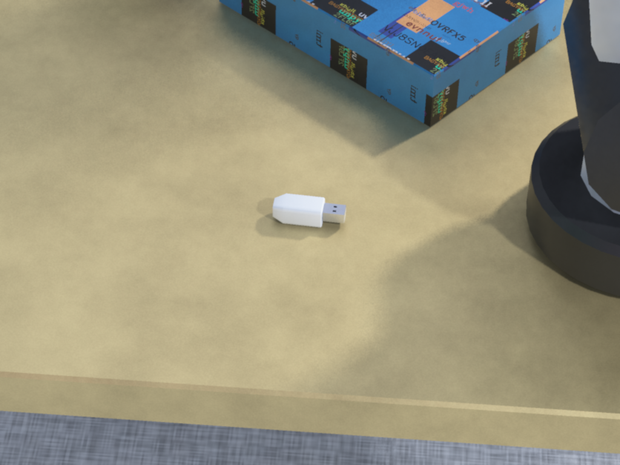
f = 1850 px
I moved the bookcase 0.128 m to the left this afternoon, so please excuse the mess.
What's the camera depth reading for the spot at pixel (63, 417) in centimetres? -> The camera is 202.9 centimeters from the spot at pixel (63, 417).
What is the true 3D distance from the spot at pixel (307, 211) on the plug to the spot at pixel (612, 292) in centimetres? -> approx 16.8 centimeters
